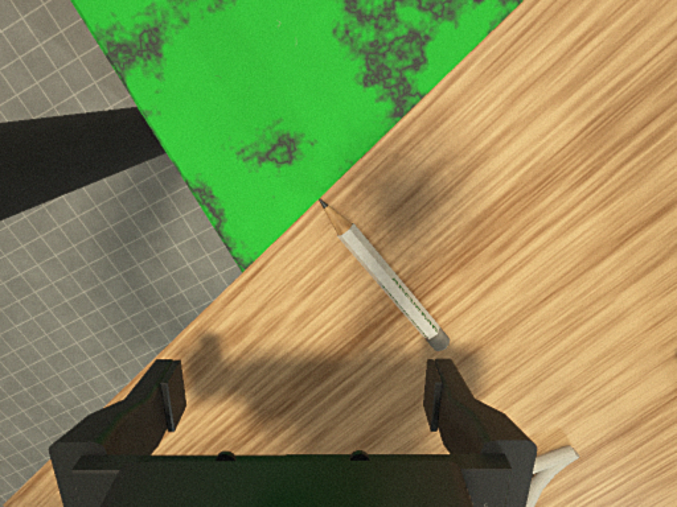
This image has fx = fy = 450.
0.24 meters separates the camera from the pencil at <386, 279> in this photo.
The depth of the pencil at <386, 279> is 0.24 meters.
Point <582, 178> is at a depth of 0.232 meters.
